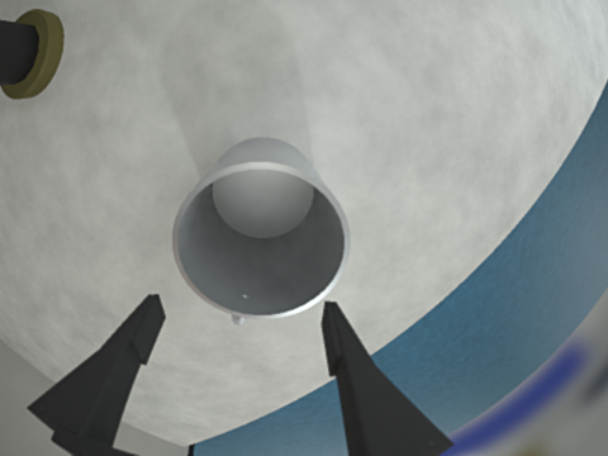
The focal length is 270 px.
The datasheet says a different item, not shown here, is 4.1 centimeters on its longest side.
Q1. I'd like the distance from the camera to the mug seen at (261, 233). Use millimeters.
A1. approximately 230 mm

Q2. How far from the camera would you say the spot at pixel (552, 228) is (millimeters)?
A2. approximately 1281 mm

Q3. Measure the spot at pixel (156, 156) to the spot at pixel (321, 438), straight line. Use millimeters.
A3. approximately 2794 mm

